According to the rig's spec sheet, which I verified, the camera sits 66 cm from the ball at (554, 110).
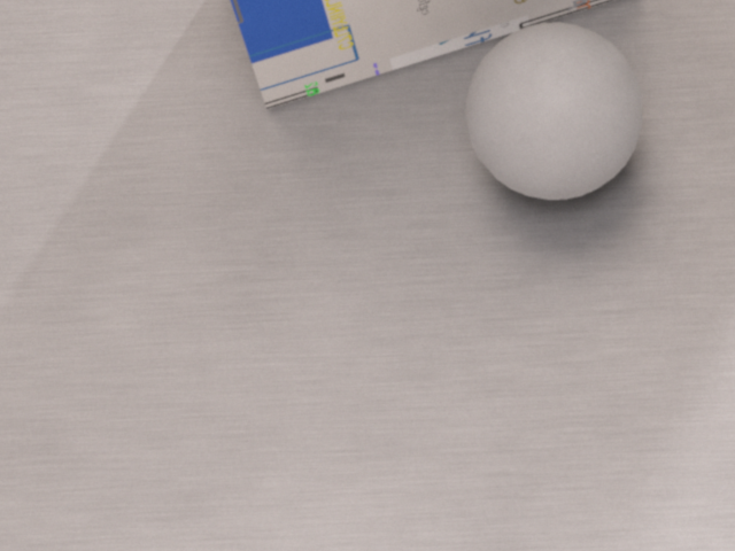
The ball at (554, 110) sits 66 cm from the camera.
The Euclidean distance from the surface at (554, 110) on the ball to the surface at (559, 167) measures 1 cm.
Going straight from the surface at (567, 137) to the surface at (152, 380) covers 9 cm.
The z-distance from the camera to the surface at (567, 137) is 66 cm.
